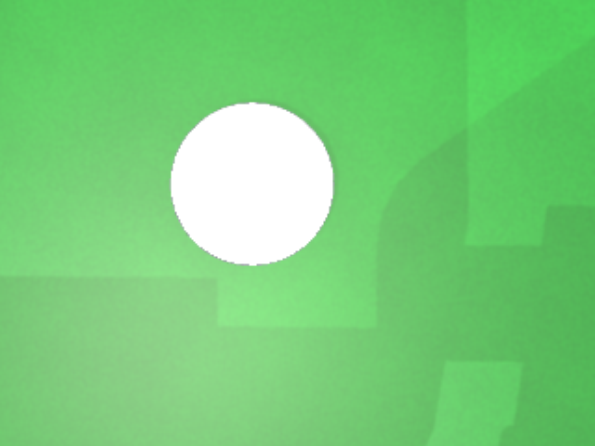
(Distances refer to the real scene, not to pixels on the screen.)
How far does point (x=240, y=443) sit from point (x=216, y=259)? roughly 2.7 cm
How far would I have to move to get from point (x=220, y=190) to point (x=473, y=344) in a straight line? roughly 4.2 cm
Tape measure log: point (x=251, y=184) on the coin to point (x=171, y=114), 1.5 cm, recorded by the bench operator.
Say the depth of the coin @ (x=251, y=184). roughly 14.4 cm
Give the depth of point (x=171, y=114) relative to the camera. roughly 14.5 cm
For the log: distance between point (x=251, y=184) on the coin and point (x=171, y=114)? 1.5 cm
